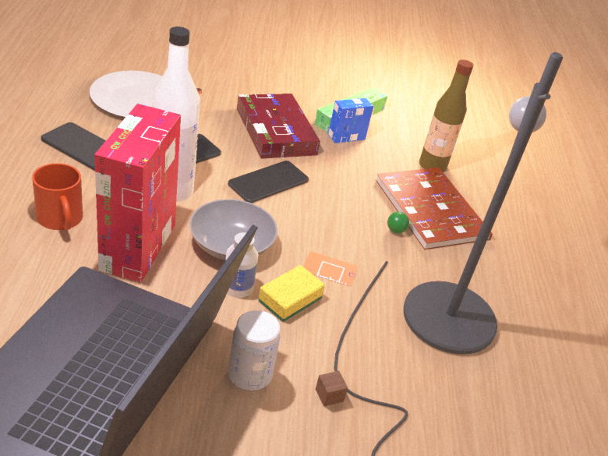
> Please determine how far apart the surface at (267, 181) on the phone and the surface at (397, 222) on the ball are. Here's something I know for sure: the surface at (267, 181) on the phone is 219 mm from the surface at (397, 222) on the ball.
219 mm
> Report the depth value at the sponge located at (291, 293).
About 974 mm
